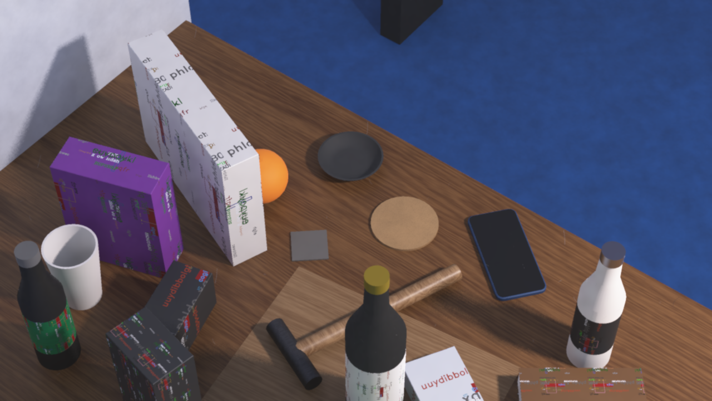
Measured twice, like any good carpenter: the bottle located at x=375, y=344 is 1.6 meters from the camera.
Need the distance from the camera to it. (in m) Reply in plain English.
It's 1.6 meters.
